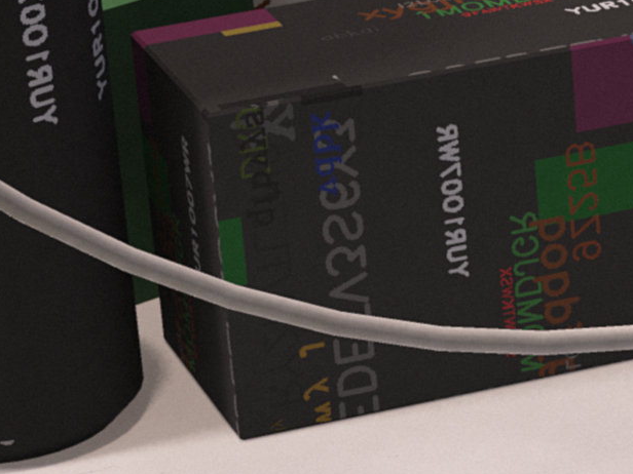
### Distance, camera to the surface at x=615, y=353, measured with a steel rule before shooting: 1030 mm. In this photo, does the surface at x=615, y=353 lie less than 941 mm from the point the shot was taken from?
no

